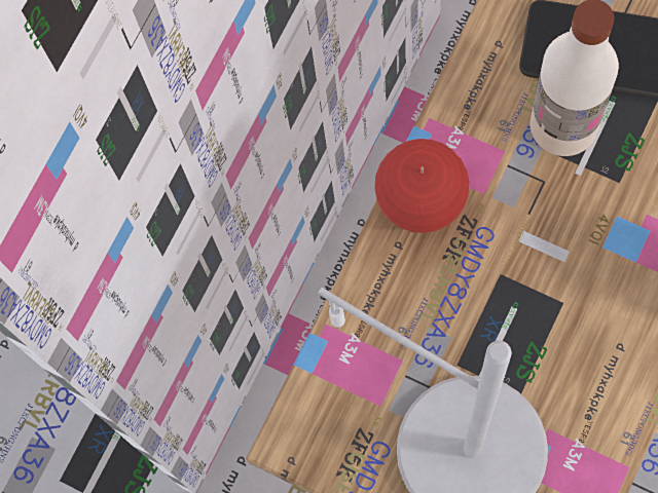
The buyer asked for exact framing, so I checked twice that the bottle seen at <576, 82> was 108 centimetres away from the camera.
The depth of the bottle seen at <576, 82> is 108 centimetres.
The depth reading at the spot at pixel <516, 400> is 115 centimetres.
